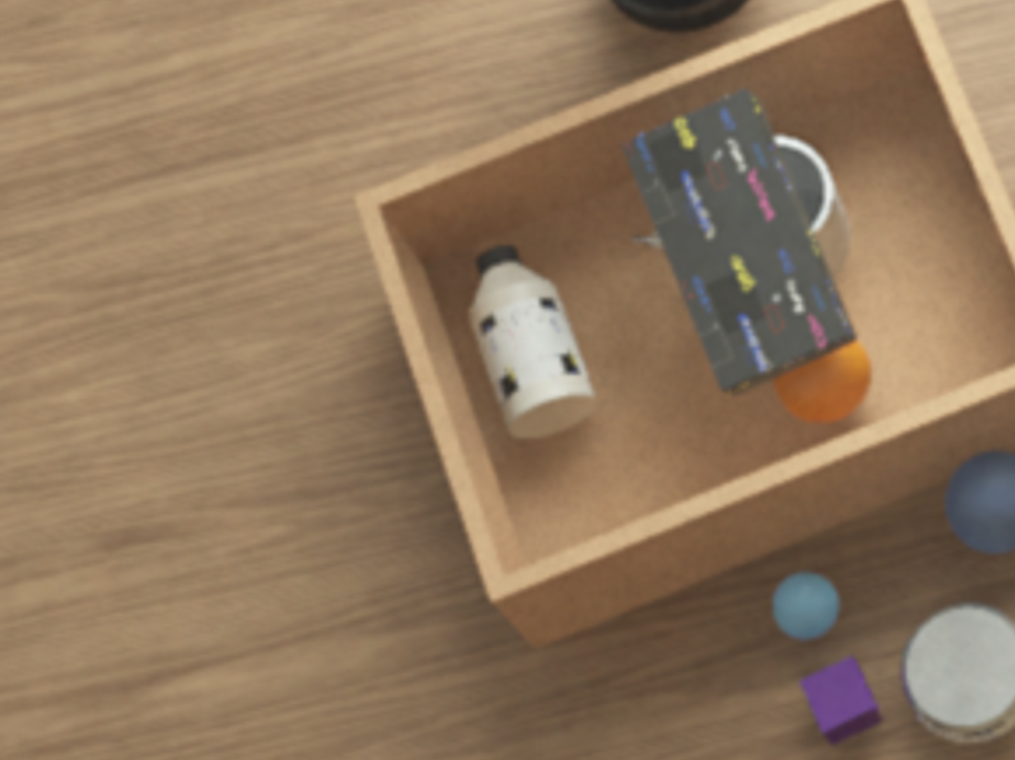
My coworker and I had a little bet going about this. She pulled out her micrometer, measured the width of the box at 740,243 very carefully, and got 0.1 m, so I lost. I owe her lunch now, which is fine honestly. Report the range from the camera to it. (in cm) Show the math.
Physical size: about 10.0 cm (as stated)
Edge pixels: (674, 268), (807, 214)
Size in the image = sqrt((807 - 674)^2 + (268 - 214)^2) = 144 px
Focal length: about 3750 px
Distance = focal length * physical size / size in the image = 3750 * 10.0 / 144 = 260.4 cm
